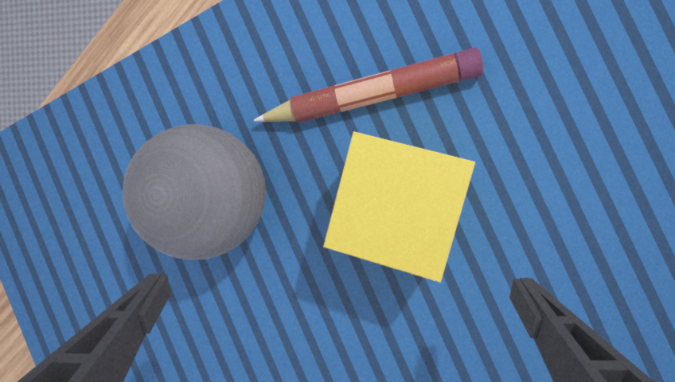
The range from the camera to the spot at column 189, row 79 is 8.3 inches.
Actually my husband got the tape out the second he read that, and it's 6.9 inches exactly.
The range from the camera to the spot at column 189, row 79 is 6.9 inches.
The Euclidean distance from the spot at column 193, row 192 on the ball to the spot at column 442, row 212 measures 2.9 inches.
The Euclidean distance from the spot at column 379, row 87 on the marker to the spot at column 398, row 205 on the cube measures 1.9 inches.
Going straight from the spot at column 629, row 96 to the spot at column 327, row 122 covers 4.1 inches.
